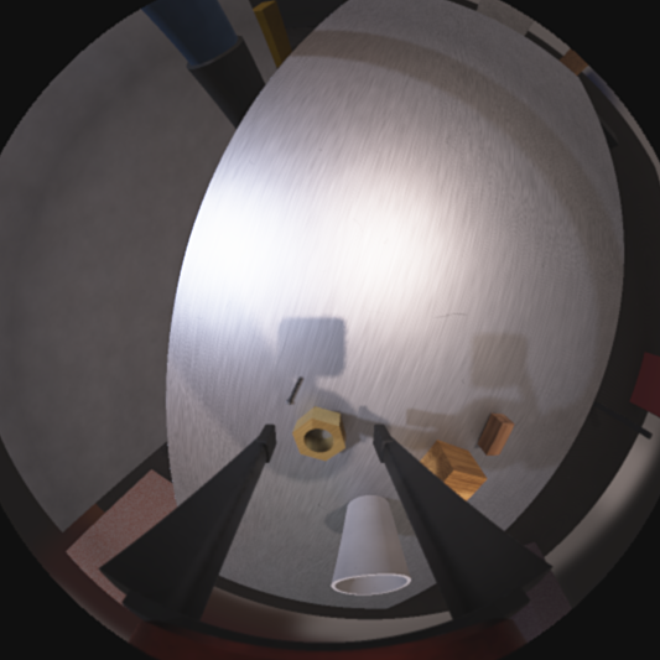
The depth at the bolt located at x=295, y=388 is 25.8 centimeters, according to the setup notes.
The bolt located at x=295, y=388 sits 25.8 centimeters from the camera.
